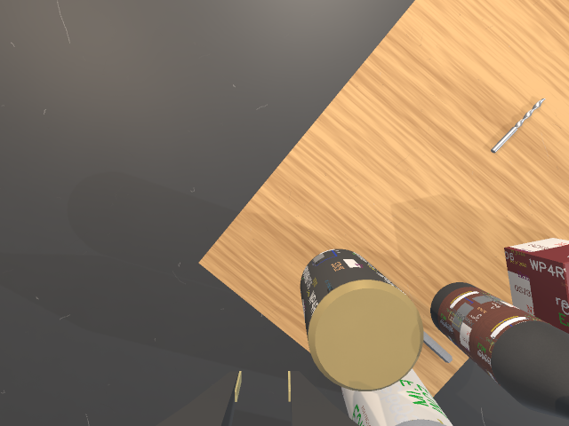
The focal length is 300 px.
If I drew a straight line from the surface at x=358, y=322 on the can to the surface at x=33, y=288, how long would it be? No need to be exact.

32 centimetres

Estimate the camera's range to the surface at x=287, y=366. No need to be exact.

31 centimetres

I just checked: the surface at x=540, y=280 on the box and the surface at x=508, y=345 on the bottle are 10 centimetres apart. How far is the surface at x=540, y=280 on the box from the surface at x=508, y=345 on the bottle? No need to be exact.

10 centimetres

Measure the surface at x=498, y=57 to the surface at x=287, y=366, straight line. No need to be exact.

38 centimetres

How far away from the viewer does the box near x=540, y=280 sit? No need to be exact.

27 centimetres

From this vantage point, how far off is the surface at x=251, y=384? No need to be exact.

33 centimetres

